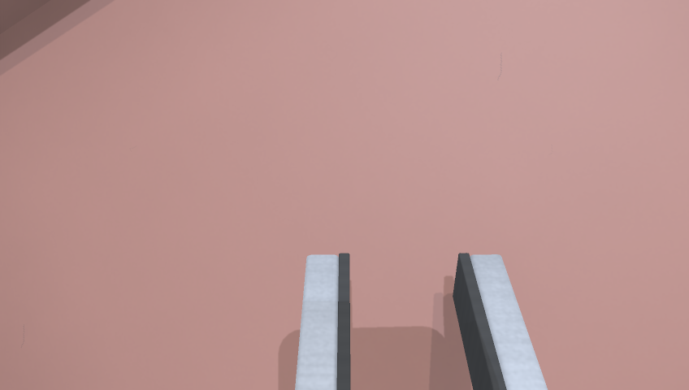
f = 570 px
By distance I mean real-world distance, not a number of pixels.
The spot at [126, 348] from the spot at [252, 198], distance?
~1.8 inches
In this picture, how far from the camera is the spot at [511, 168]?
~4.6 inches
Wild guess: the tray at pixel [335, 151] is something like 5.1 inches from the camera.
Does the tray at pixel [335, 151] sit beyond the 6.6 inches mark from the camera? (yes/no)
no
